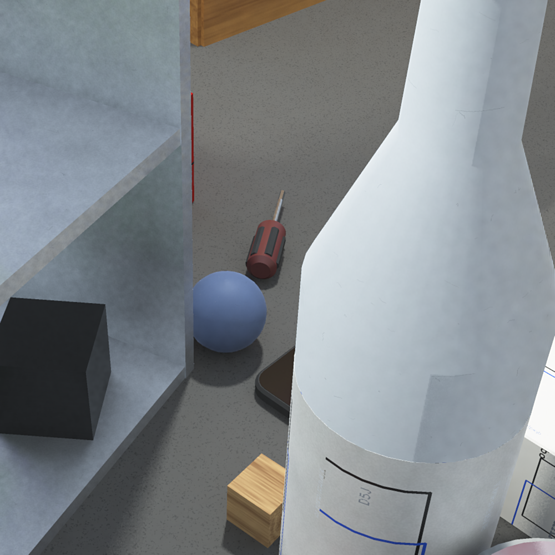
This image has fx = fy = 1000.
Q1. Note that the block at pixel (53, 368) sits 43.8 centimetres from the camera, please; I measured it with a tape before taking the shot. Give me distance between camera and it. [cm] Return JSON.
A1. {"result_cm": 43.8}

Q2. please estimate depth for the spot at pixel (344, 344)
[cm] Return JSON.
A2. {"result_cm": 26.9}

